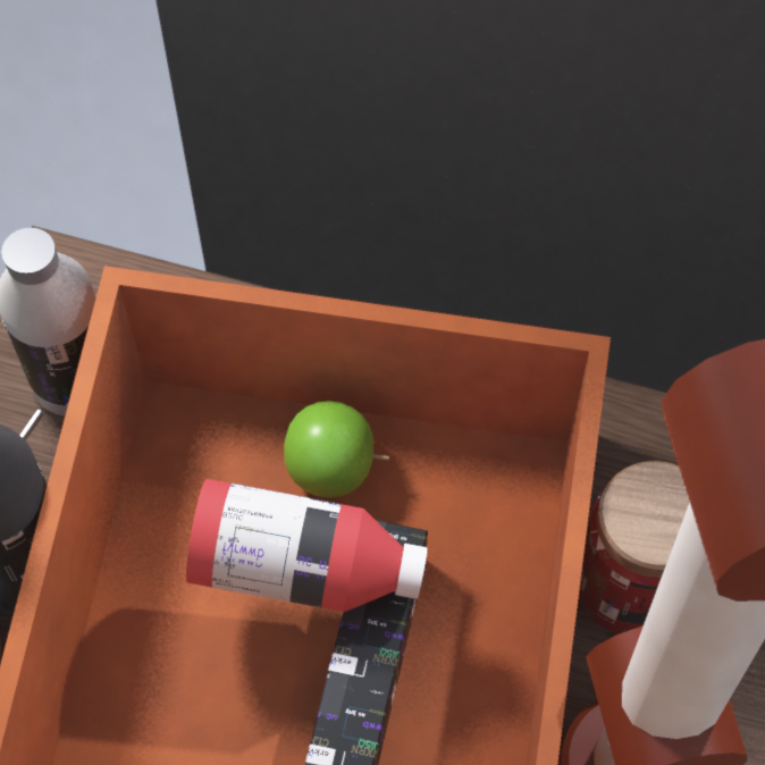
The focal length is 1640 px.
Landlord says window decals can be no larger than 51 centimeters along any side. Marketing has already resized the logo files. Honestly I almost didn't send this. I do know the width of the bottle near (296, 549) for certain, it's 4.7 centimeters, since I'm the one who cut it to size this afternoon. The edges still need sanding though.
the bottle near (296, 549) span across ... 4.7 centimeters
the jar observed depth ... 71.9 centimeters
